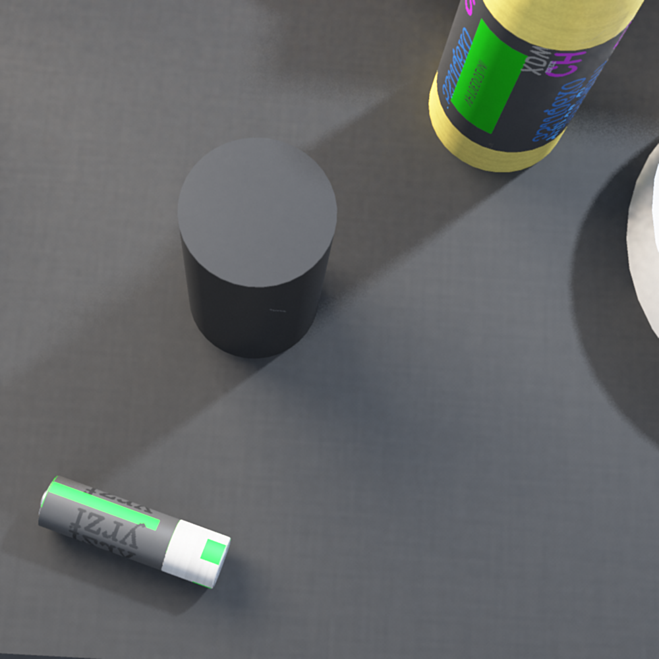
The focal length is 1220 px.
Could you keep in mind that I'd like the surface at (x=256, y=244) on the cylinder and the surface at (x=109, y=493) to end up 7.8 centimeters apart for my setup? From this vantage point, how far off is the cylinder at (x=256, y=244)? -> ~28.8 centimeters
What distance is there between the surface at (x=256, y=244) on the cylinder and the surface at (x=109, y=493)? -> ~8.8 centimeters
